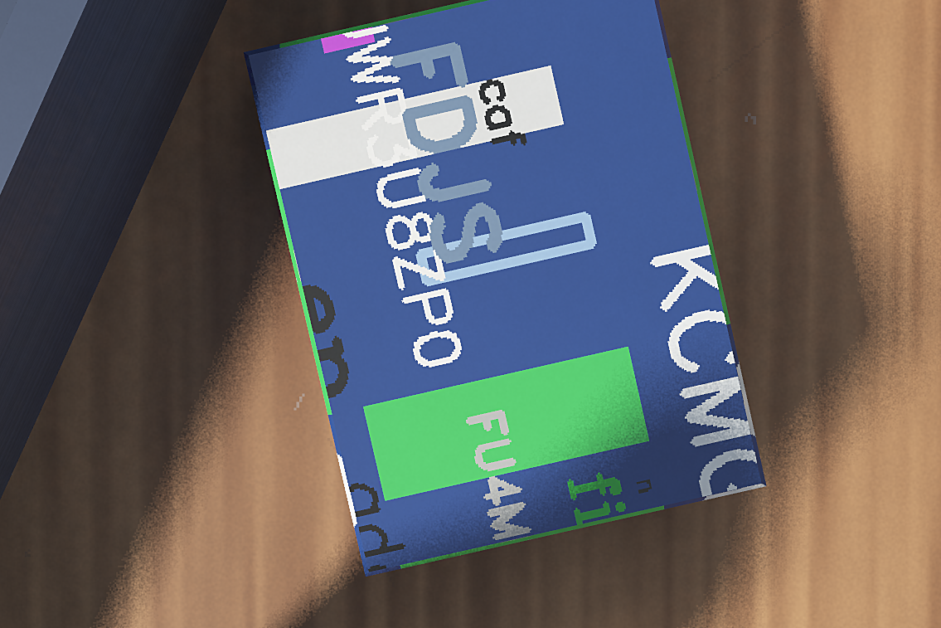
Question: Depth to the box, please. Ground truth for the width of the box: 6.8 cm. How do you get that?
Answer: Real size ≈ 6.8 cm (given)
Opposite edges: (304, 314), (707, 222)
Size in pixels = sqrt((707 - 304)^2 + (314 - 222)^2) = 413 px
Focal length ≈ 1480 px
Depth = focal length * real size / size in pixels = 1480 * 6.8 / 413 = 24.4 cm
